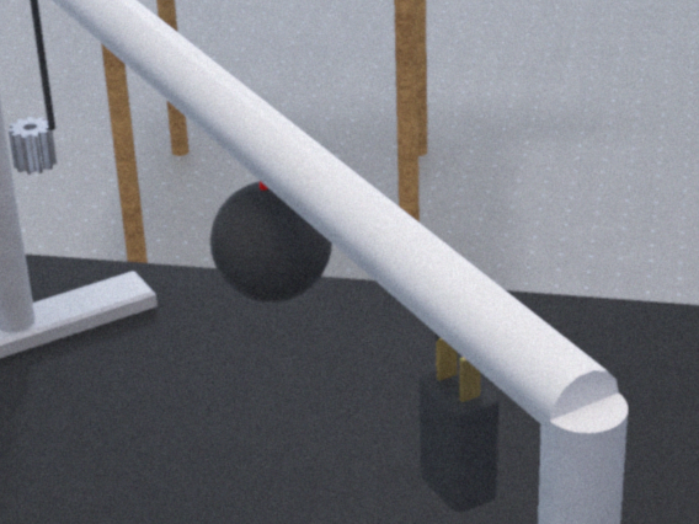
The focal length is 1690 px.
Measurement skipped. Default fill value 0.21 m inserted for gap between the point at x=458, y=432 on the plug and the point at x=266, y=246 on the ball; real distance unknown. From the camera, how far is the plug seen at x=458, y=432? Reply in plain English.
The plug seen at x=458, y=432 sits about 0.496 m away.
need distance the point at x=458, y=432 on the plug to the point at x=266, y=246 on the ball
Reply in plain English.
I'd say 0.111 m.
